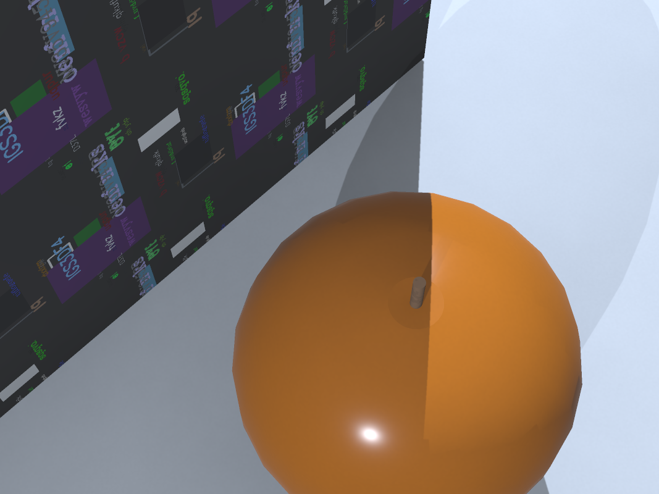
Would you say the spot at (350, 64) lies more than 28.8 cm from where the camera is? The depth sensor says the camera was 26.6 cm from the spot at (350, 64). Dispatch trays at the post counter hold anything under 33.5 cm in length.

Nope.

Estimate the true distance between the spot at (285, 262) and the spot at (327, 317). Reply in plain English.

The Euclidean distance from the spot at (285, 262) to the spot at (327, 317) measures 1.8 cm.

